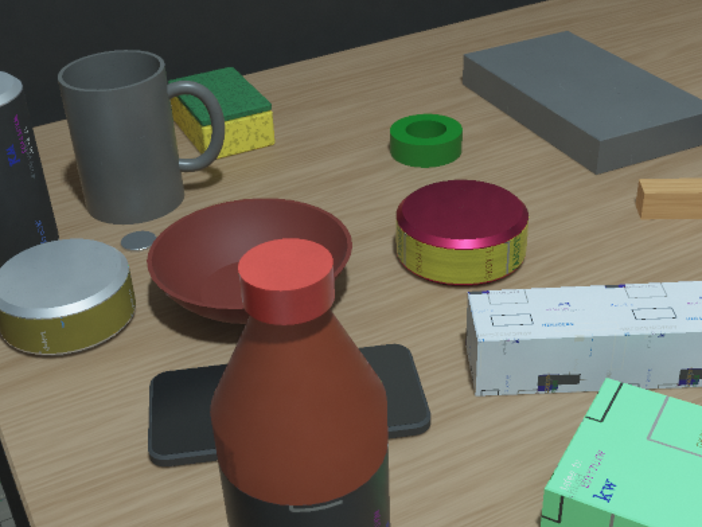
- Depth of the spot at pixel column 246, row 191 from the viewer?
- 0.745m
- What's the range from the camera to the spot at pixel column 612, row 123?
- 0.749m
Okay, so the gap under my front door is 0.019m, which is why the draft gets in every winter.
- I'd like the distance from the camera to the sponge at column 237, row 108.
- 0.783m
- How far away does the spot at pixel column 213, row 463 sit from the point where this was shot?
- 0.504m
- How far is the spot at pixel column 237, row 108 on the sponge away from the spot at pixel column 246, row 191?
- 0.079m
